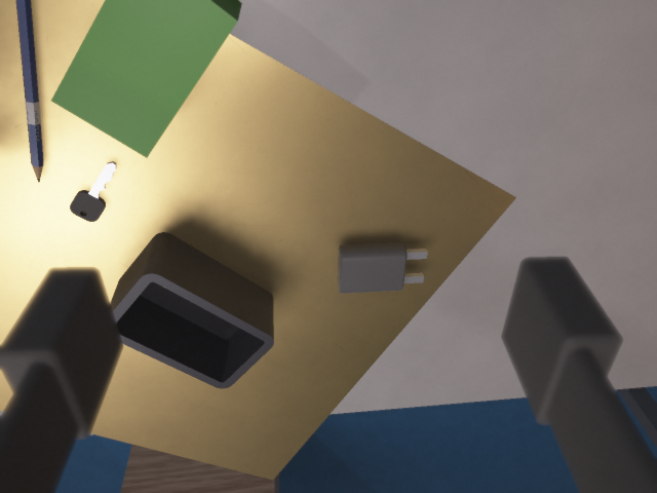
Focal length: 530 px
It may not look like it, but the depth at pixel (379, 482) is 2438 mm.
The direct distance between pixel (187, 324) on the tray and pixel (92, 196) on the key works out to 135 mm.
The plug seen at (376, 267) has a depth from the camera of 432 mm.
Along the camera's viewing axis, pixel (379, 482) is 2438 mm out.
